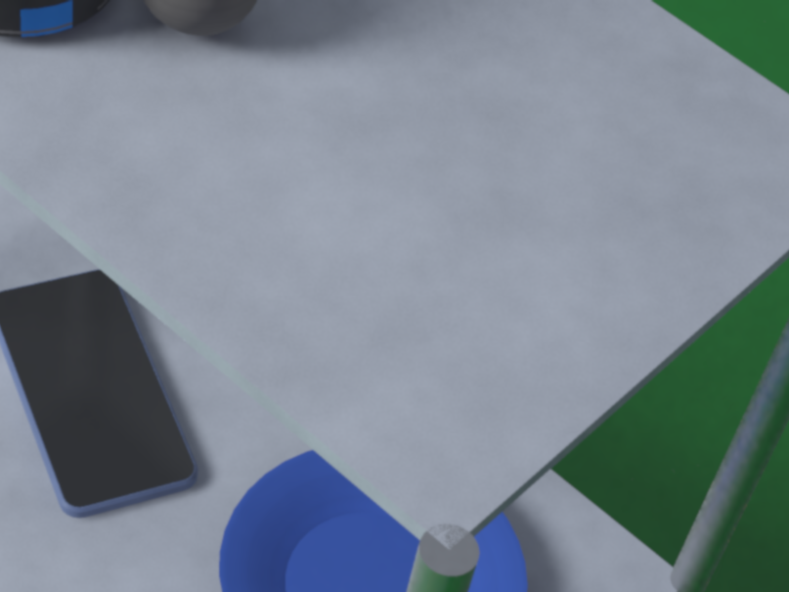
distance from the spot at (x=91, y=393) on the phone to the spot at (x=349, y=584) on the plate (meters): 0.166
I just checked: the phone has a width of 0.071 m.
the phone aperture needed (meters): 0.071
